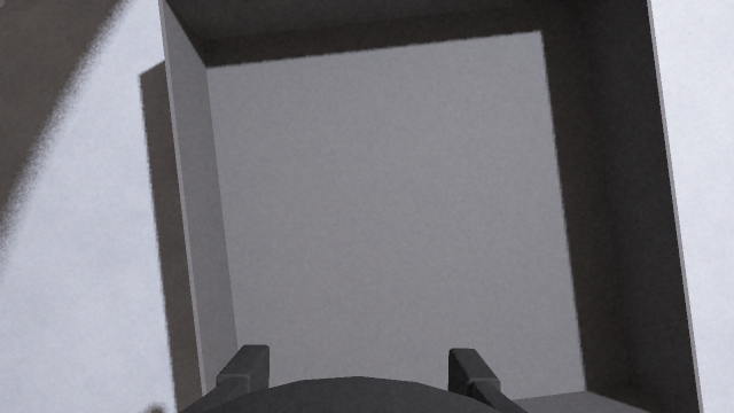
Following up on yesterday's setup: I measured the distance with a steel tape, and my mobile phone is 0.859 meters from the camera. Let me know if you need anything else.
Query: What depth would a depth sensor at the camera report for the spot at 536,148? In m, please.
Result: ~0.359 meters.
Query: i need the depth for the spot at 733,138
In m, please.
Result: ~0.366 meters.
